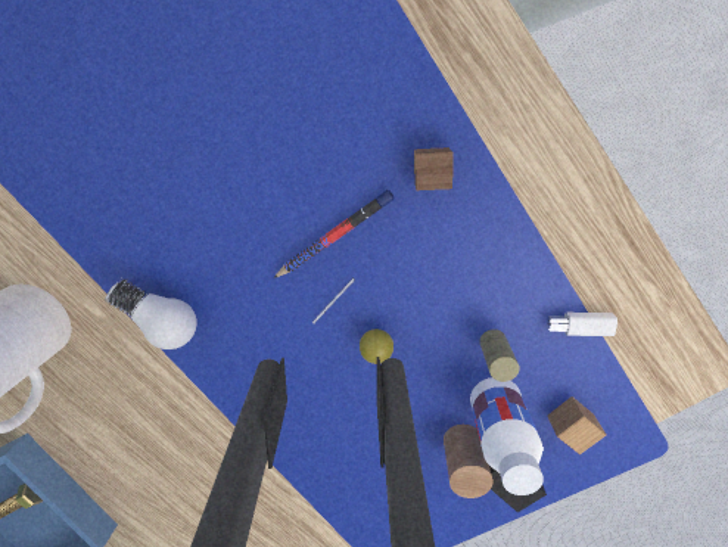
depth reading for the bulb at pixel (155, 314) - 15.3 inches.
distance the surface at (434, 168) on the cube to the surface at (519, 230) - 3.8 inches.
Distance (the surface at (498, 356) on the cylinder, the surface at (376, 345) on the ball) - 4 inches.
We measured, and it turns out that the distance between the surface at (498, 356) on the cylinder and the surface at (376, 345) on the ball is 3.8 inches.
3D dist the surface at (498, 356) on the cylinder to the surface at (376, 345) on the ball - 3.8 inches.
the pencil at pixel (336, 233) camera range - 14.5 inches.
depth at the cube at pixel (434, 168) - 12.9 inches.
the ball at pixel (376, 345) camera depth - 15.1 inches.
